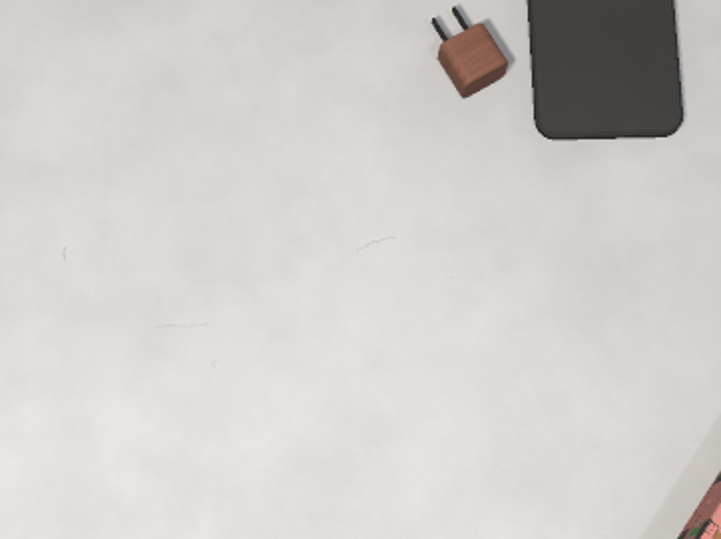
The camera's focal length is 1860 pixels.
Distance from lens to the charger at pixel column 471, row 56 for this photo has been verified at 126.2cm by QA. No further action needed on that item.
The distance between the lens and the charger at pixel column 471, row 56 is 126.2cm.
